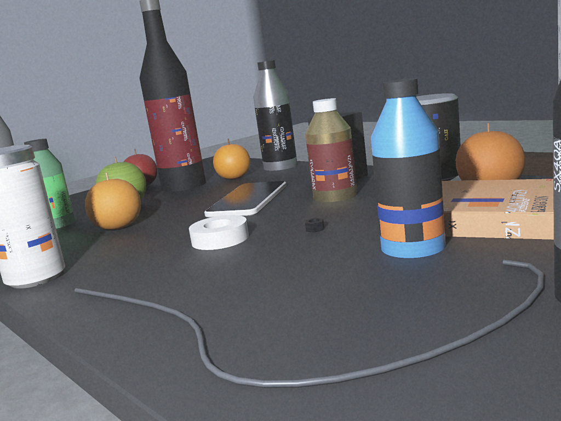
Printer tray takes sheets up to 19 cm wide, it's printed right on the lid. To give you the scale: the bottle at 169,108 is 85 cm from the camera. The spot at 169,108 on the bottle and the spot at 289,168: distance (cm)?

21.9 cm.

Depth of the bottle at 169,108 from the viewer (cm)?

85 cm.

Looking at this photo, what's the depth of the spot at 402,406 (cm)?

29.2 cm.

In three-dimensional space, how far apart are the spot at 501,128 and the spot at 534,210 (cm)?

427.3 cm.

